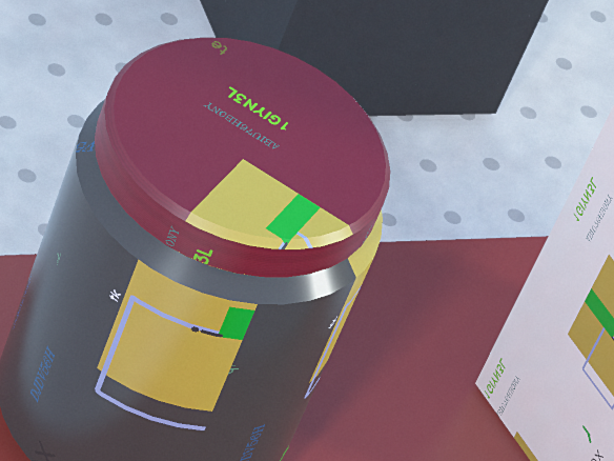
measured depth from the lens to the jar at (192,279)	0.92 m
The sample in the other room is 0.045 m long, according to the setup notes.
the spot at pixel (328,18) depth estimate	2.117 m
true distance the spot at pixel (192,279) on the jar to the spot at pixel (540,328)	0.157 m
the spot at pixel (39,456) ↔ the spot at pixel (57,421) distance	0.017 m
